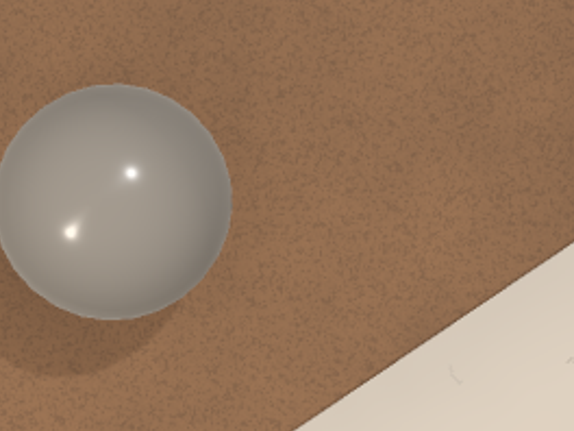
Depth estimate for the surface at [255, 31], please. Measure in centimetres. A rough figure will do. 17 cm
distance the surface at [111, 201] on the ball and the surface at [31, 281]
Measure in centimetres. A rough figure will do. 2 cm
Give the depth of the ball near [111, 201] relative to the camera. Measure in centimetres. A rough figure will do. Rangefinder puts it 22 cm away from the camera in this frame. 22 cm
